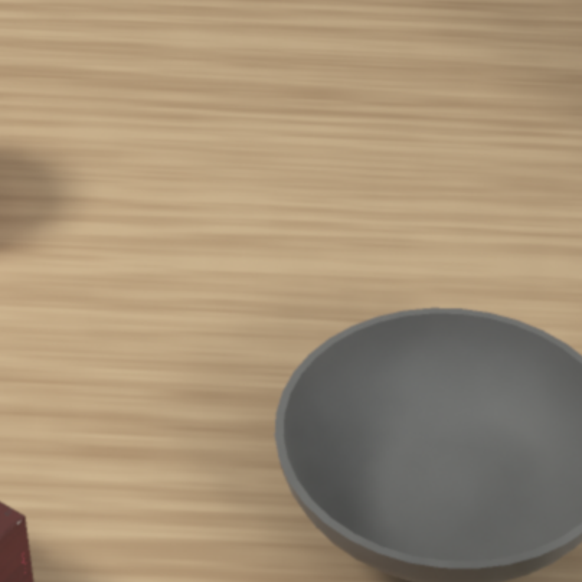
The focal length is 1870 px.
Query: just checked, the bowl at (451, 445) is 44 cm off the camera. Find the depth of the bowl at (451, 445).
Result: 44 cm.
